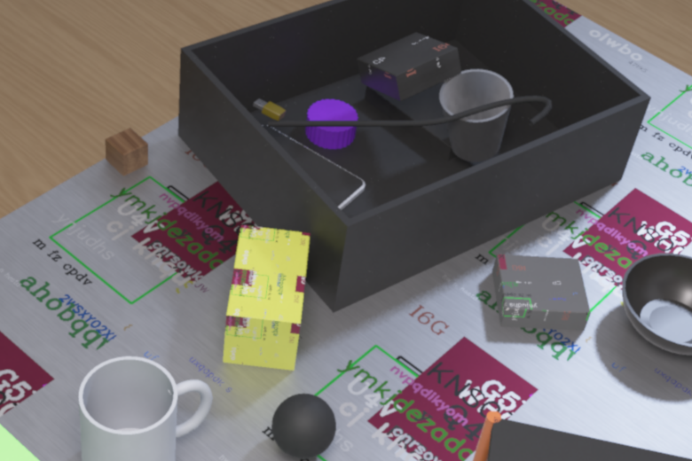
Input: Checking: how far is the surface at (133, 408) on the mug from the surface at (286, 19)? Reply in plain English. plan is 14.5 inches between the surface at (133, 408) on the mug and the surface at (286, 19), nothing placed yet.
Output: Going straight from the surface at (133, 408) on the mug to the surface at (286, 19) covers 19.3 inches.
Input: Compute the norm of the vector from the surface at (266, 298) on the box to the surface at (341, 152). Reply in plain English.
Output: Measured in 3D, the distance from the surface at (266, 298) on the box to the surface at (341, 152) is 11.8 inches.
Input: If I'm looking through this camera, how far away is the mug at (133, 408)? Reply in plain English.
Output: Along the camera's viewing axis, the mug at (133, 408) is 43.7 inches out.
